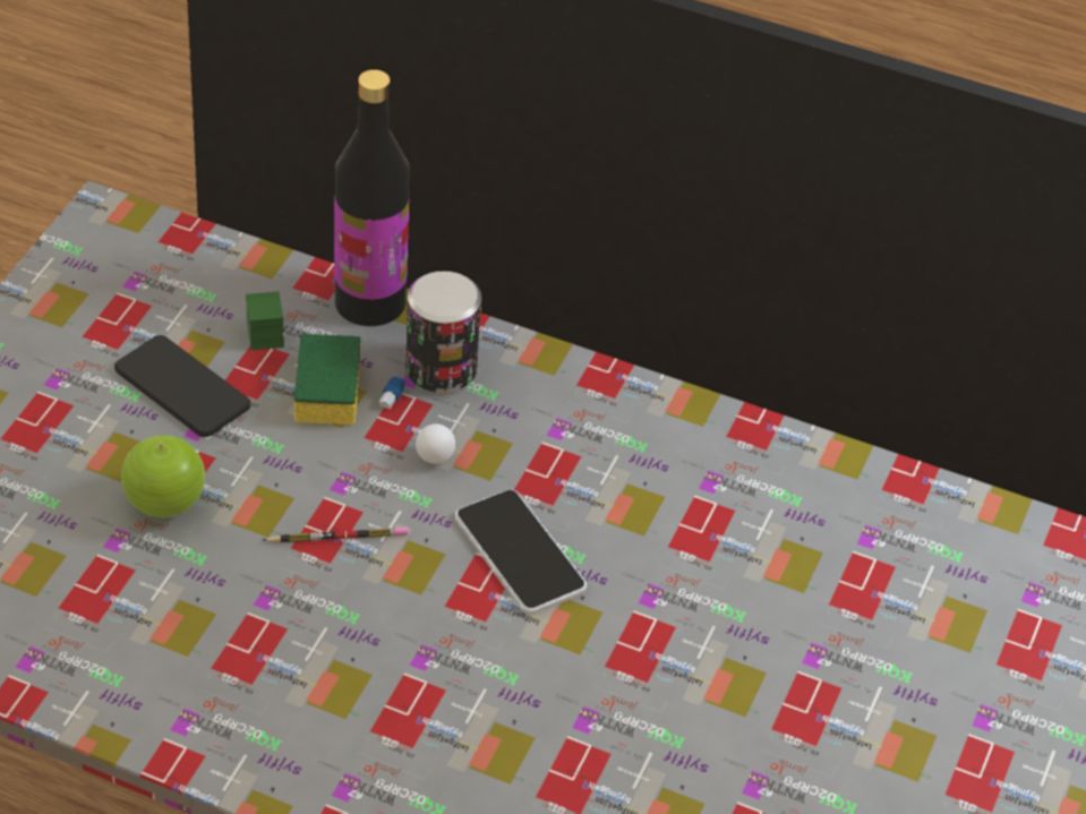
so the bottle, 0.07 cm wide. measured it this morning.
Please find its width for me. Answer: About 0.07 m, going by the photo. Is 0.07 cm a typo?
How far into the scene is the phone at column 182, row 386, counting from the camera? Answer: 2.62 m.
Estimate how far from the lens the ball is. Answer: 2.54 m.
